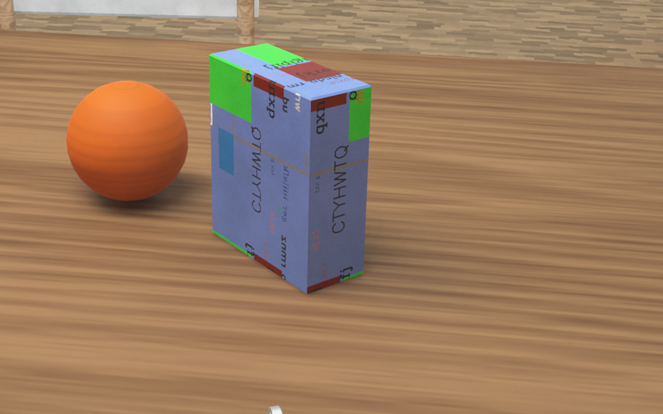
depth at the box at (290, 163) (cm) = 42.2
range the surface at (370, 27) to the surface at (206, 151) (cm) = 312.3
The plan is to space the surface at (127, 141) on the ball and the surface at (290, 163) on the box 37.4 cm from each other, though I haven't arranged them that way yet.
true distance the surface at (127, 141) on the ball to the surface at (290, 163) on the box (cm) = 9.6
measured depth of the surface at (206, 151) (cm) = 57.6
